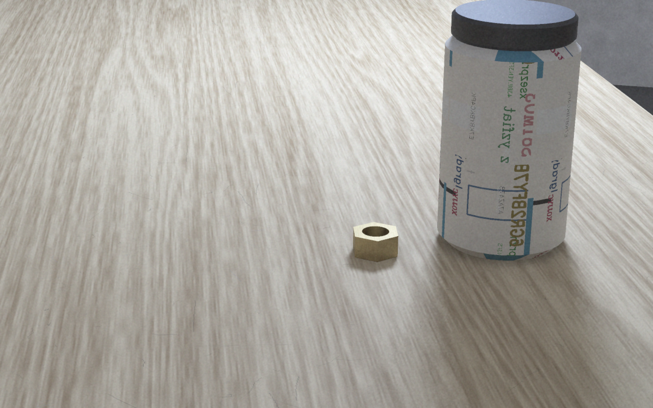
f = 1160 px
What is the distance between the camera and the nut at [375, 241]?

68.1 cm

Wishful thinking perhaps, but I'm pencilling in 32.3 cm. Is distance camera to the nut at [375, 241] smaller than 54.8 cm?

no

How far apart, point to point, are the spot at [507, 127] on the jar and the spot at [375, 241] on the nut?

10.2 cm

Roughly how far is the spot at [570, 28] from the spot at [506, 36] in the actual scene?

3.9 cm

